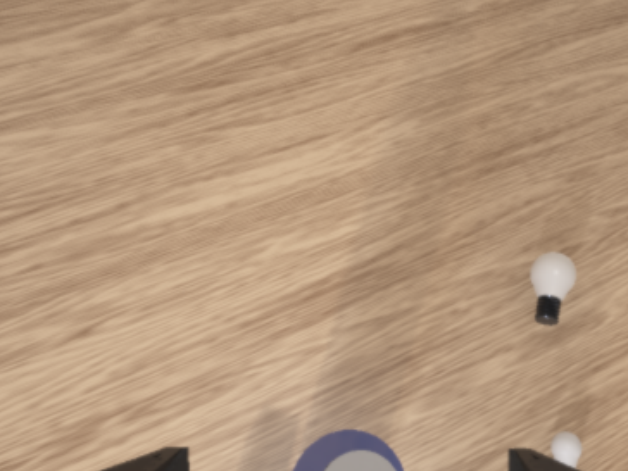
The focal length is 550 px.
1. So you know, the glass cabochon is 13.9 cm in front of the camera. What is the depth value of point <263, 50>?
Approximately 46.8 cm.
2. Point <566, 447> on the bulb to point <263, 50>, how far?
Approximately 37.6 cm.
